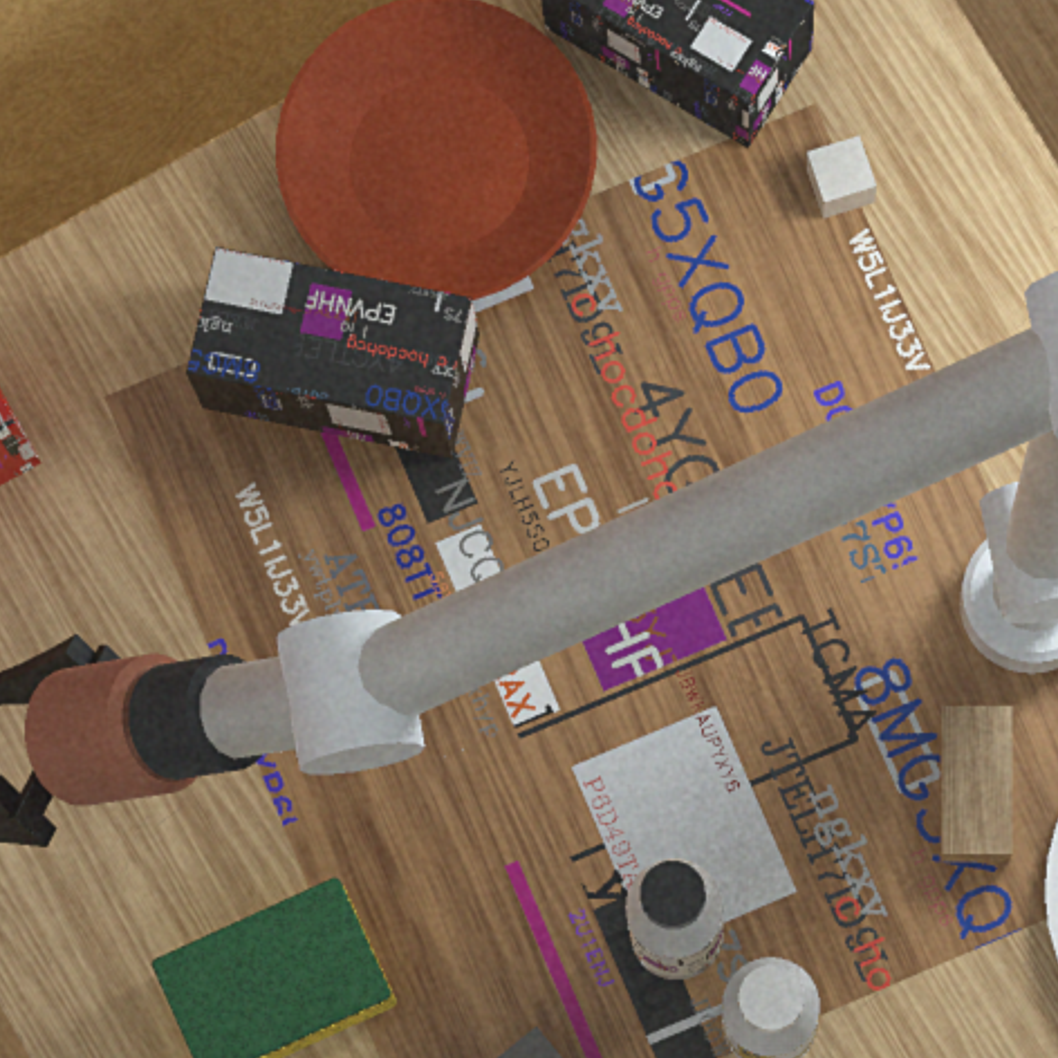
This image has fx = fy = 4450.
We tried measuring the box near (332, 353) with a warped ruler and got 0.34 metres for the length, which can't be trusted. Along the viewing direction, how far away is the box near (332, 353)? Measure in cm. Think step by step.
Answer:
Real size ≈ 13.3 cm
Opposite edges: (198, 325), (470, 379)
Size in the image = √((470 − 198)² + (379 − 325)²) = 277 px
Depth = focal length × real size ÷ size in the image = 4450 × 13.3 ÷ 277 = 213.7 cm
